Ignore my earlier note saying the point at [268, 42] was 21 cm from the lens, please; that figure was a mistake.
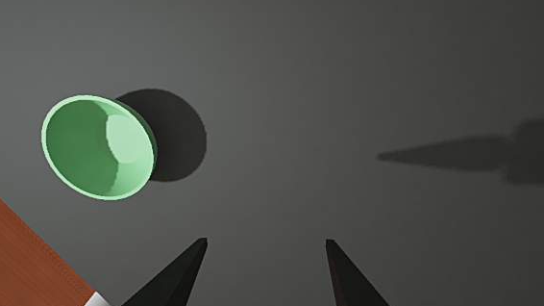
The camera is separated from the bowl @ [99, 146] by 25 cm.
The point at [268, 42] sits 22 cm from the camera.
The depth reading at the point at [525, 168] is 26 cm.
